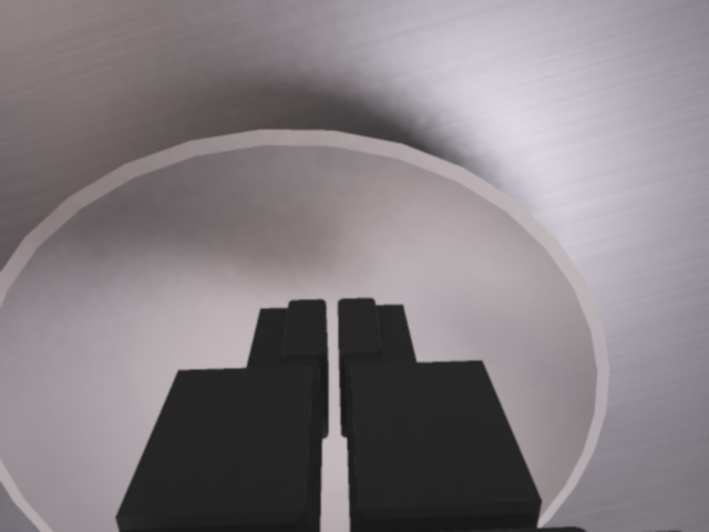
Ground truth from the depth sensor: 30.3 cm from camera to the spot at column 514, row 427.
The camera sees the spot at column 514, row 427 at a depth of 30.3 cm.
